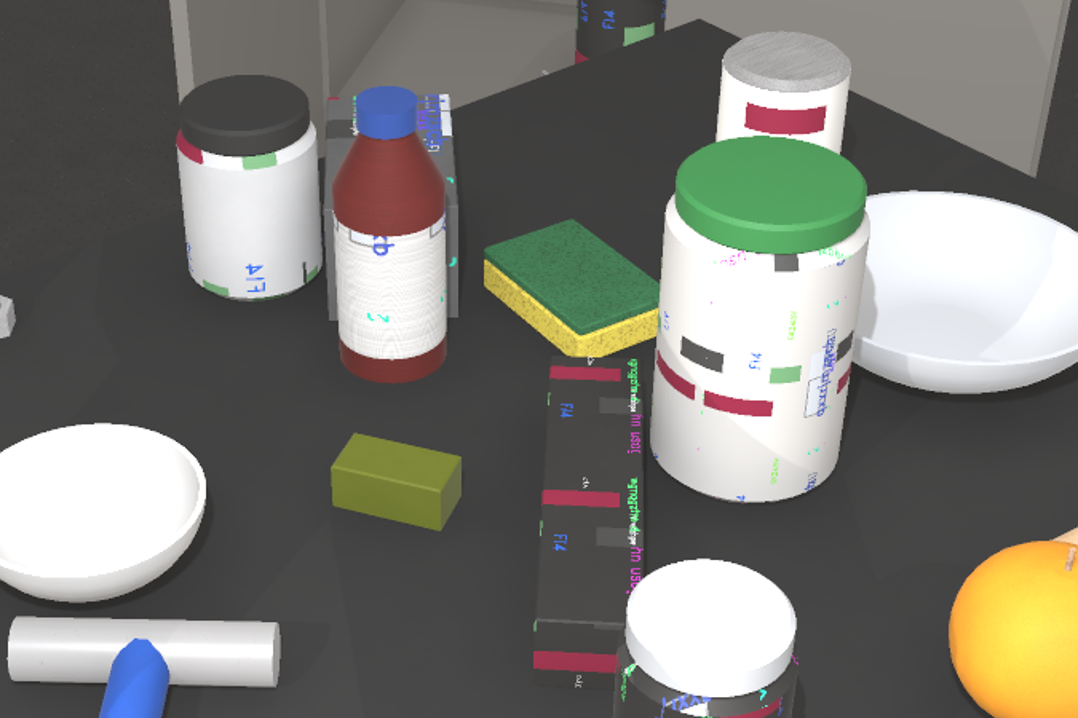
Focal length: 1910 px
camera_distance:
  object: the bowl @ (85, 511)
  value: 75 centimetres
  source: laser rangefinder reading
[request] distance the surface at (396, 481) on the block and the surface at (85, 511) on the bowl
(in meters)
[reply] Straight line: 0.124 m.
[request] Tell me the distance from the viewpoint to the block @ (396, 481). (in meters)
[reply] 0.735 m.
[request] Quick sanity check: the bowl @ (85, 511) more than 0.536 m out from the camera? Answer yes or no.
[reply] Yes
